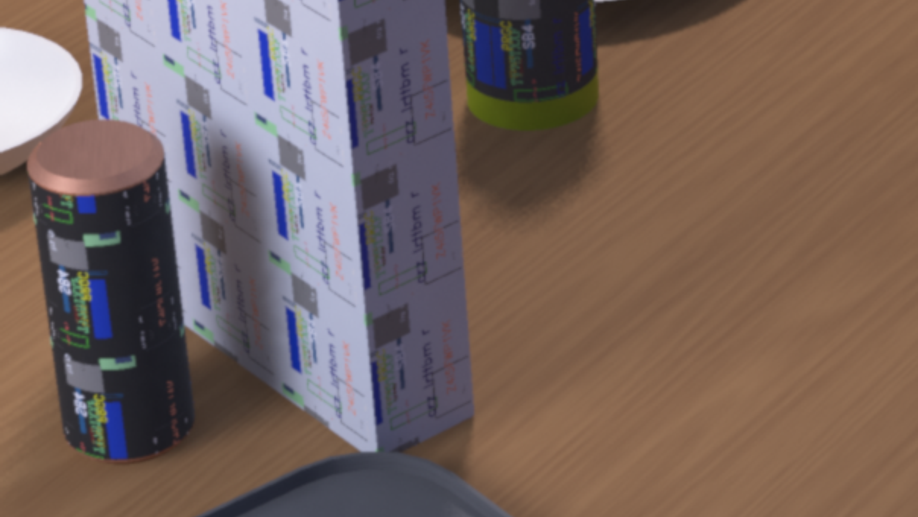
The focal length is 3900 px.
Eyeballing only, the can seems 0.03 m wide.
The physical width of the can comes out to 0.05 m.
